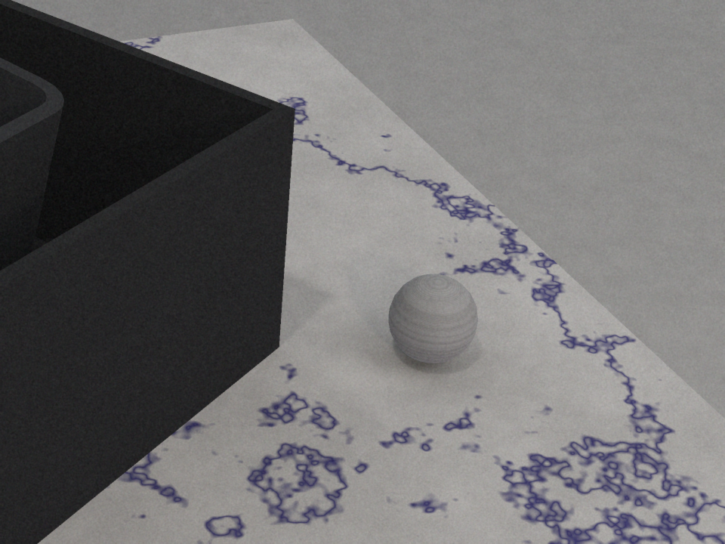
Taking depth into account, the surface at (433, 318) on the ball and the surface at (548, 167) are 73.7 in apart.
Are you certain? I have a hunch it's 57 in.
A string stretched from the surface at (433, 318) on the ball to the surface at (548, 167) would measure 73.7 in.
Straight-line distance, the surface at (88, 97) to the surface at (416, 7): 95.8 in.
